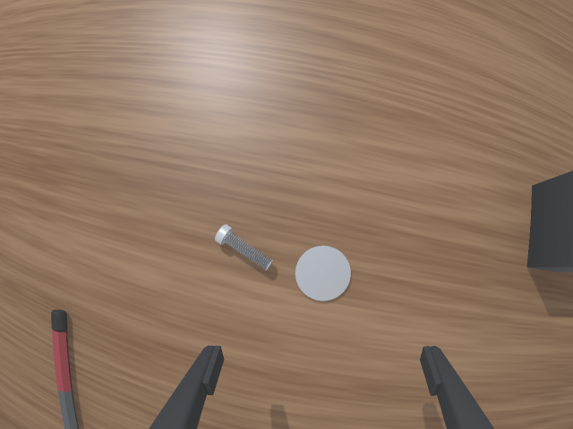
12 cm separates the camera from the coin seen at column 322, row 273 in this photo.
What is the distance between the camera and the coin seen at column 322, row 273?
The camera is 12 cm from the coin seen at column 322, row 273.

